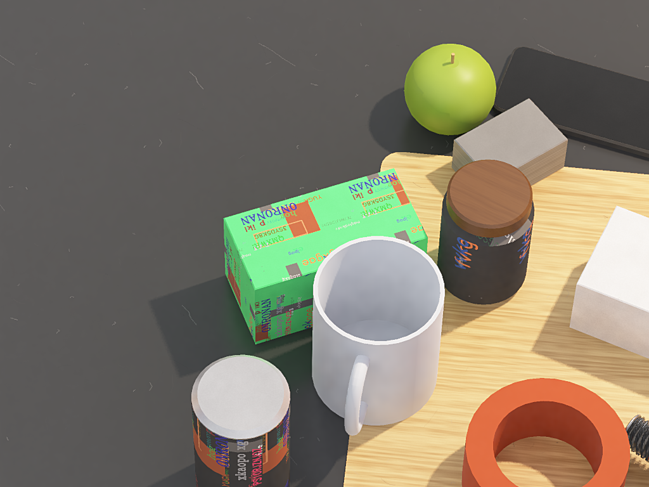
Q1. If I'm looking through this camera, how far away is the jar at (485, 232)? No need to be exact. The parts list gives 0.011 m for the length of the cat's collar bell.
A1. 1.8 m

